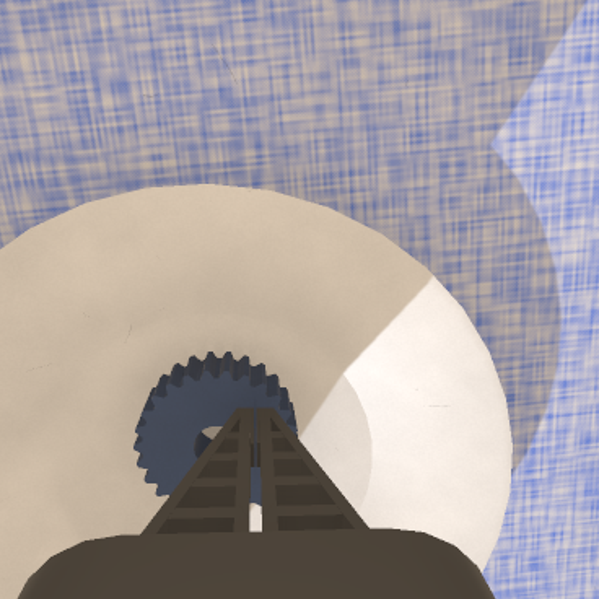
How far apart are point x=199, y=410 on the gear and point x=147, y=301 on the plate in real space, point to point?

3.9 centimeters

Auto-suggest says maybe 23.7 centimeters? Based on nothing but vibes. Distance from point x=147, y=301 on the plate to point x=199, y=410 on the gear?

3.9 centimeters

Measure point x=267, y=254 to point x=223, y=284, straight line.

1.8 centimeters

